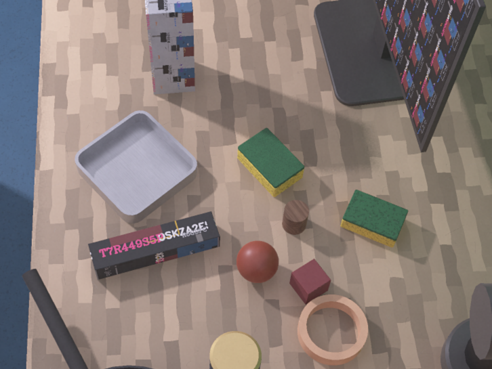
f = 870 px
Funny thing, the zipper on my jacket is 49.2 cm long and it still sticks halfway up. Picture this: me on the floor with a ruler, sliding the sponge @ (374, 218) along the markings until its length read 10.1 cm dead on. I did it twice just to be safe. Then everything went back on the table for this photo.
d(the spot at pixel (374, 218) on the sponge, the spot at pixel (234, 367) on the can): 41.6 cm
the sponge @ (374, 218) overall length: 10.1 cm
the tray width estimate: 17.9 cm
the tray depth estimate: 163.8 cm
